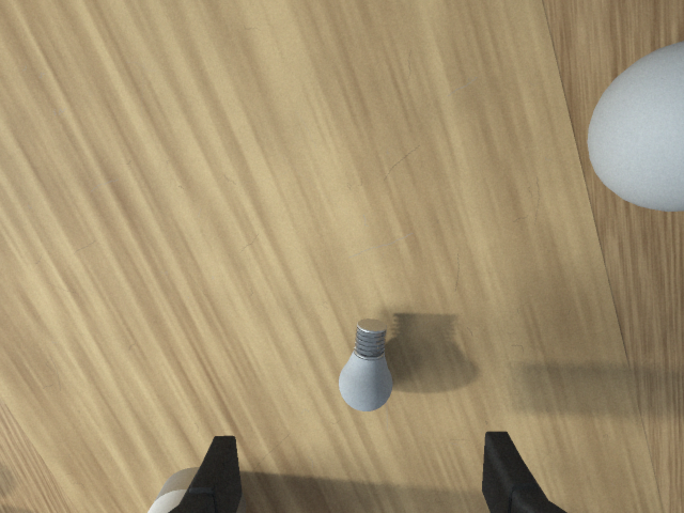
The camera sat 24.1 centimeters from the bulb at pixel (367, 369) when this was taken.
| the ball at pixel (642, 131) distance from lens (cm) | 17.1 |
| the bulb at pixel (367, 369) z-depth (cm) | 24.1 |
